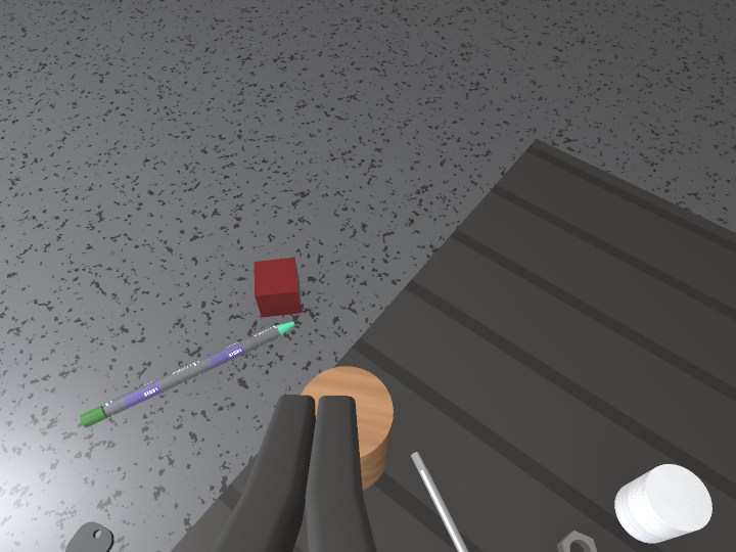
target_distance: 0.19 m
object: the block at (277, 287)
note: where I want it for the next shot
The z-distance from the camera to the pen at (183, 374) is 0.312 m.
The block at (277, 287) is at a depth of 0.325 m.
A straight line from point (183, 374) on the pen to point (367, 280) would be 0.13 m long.
